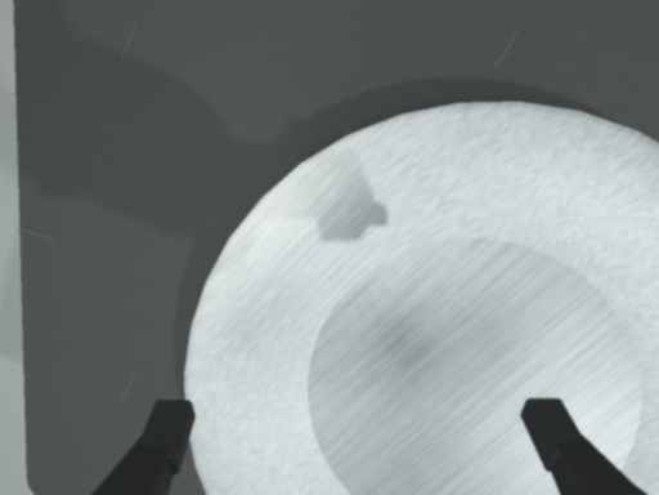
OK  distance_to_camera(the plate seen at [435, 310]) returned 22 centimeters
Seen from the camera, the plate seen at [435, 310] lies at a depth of 22 centimeters.
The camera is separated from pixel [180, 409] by 12.6 centimeters.
